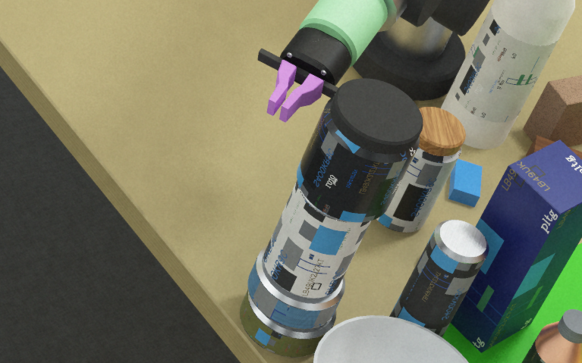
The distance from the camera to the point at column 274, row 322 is 1.99 metres.
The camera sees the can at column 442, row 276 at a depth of 1.99 metres.
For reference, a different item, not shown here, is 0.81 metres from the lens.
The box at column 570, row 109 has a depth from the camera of 2.3 metres.
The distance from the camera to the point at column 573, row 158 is 2.02 metres.
